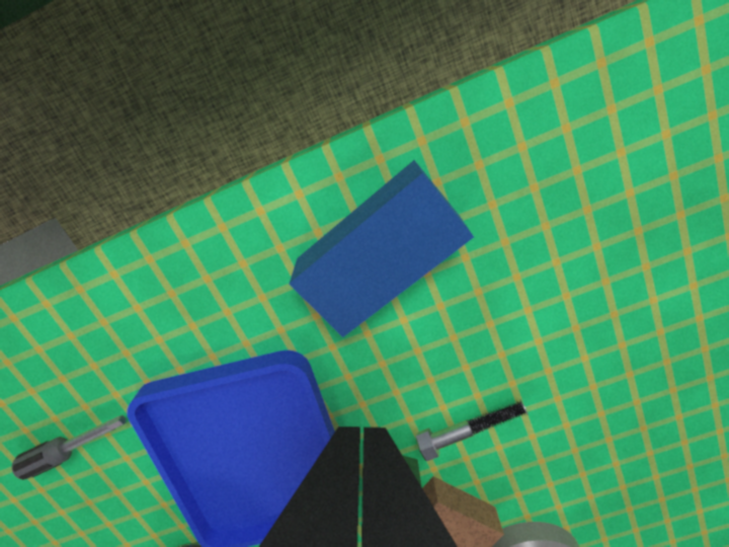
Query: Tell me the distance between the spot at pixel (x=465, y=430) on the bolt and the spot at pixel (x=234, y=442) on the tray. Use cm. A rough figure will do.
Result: Roughly 16 centimeters.
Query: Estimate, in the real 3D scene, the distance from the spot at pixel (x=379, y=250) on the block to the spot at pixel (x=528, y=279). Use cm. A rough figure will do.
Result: Looks like 11 centimeters.
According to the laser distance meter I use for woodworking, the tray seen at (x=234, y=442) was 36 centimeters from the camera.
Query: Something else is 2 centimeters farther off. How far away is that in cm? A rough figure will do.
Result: That would be 38 centimeters.
